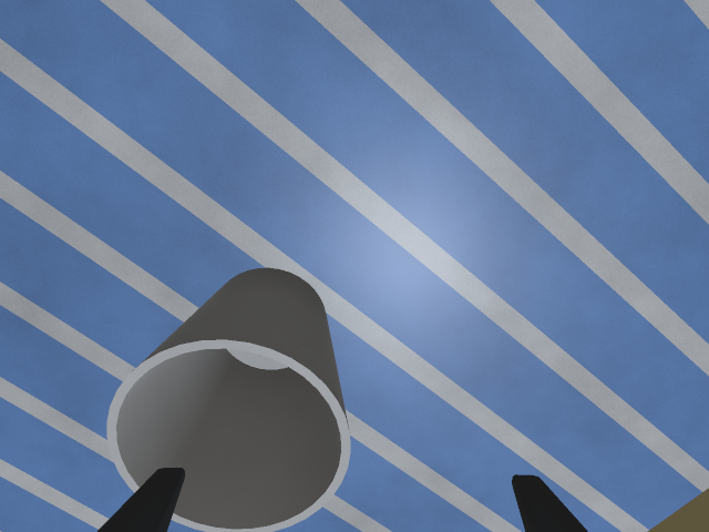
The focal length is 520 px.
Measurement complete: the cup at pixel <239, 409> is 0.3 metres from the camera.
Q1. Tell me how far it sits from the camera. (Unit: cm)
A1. 30 centimetres

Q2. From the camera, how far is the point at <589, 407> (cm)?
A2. 35.1 centimetres

